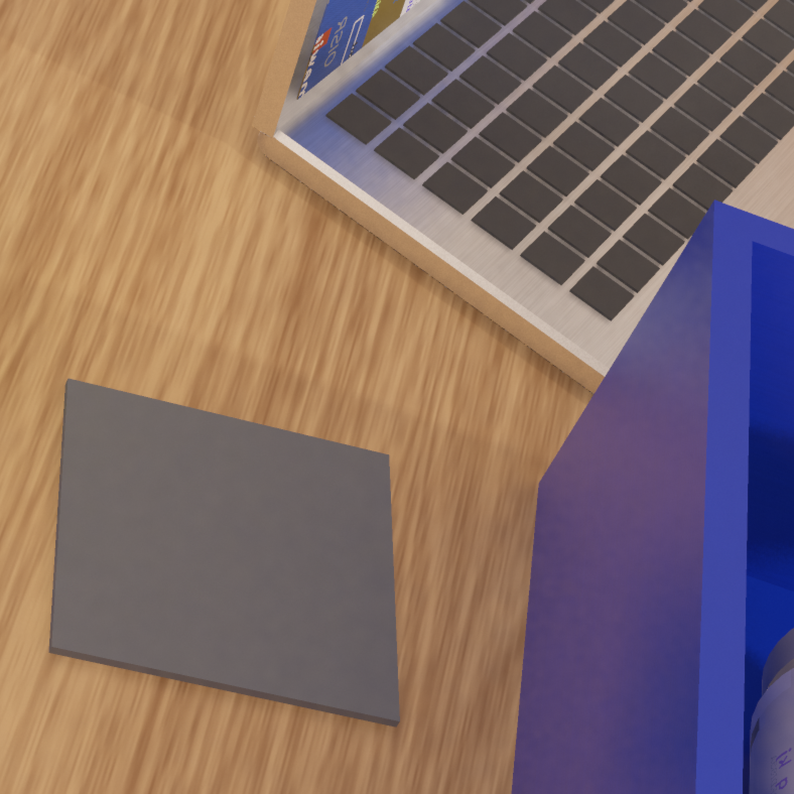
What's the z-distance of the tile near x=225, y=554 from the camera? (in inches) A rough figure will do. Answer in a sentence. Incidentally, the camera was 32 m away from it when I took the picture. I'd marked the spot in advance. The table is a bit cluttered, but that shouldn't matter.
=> Roughly 32 inches. The 32 m figure must have the wrong number or unit.
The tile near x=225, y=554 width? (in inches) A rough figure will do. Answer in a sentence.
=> I'd put it at 4 inches.
